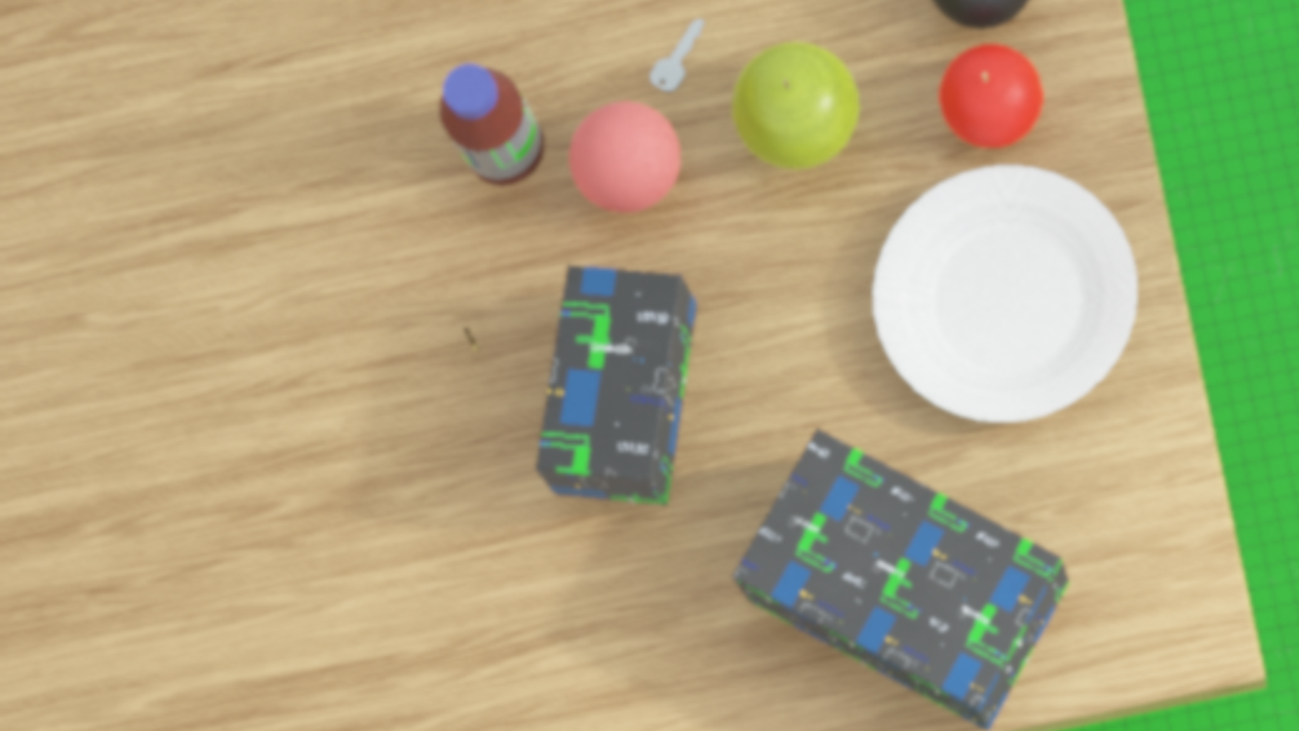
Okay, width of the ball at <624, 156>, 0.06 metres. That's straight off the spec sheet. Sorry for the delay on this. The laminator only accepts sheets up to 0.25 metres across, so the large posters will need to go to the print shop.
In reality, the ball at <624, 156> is 0.06 metres wide.
